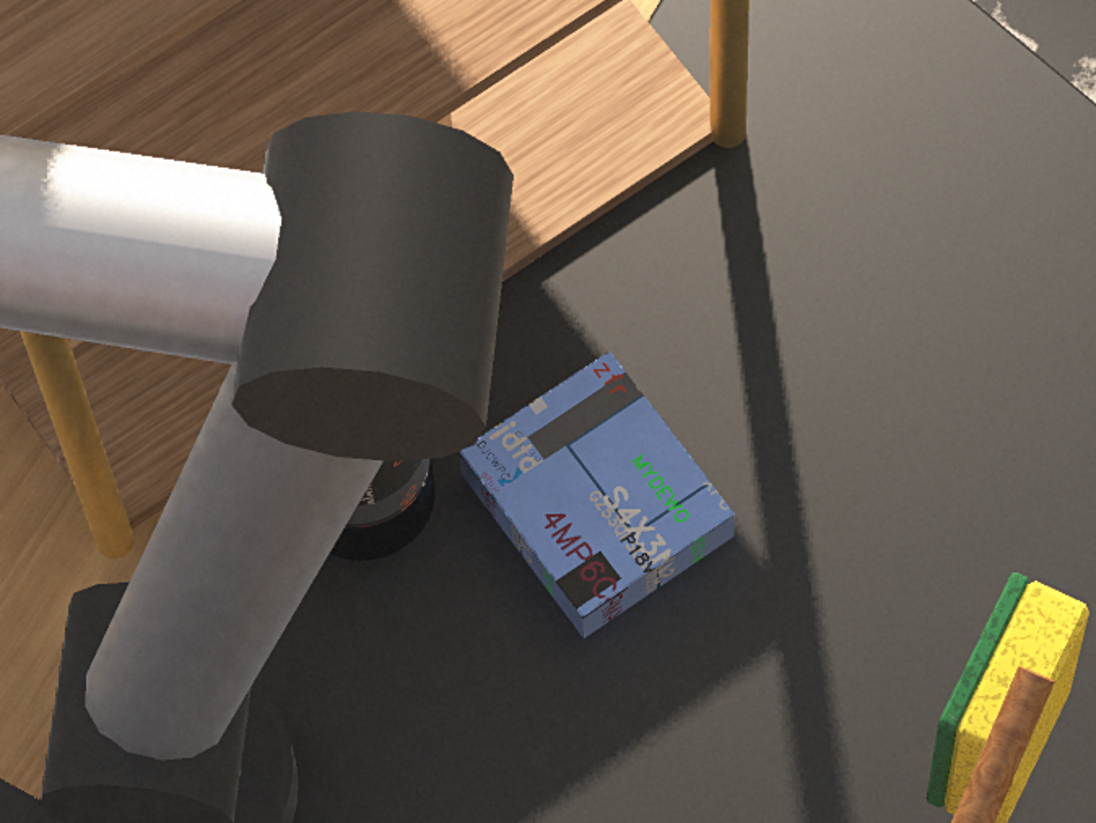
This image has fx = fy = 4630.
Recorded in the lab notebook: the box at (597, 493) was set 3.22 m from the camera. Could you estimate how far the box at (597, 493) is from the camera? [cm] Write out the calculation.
Depth = 322.0 cm (given)
No estimate is needed, so the answer is 322.0 cm.
